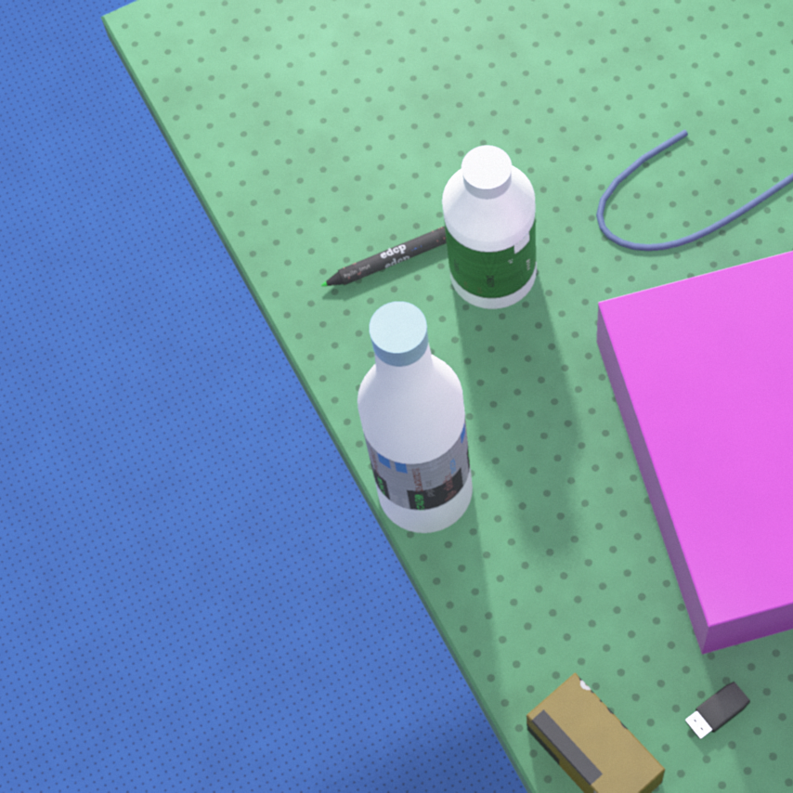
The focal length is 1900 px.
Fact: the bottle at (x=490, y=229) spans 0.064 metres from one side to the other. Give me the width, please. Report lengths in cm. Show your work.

True size ≈ 6.4 cm (given)
No estimate is needed, so the answer is 6.4 cm.
